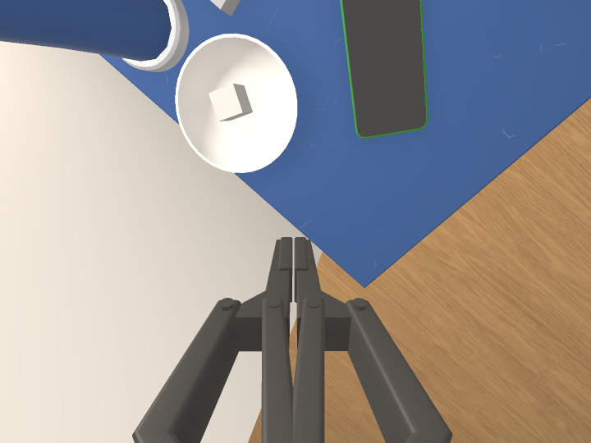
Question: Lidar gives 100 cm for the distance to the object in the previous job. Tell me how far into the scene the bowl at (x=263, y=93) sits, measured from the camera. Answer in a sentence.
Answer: The distance between the lens and the bowl at (x=263, y=93) is 34 cm.

